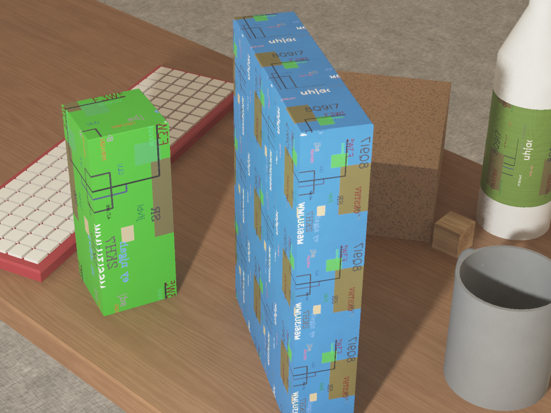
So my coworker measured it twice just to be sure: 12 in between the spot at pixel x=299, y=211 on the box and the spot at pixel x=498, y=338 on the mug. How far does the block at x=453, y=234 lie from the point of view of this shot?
58.9 in
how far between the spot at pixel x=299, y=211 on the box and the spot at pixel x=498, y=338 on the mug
12 in
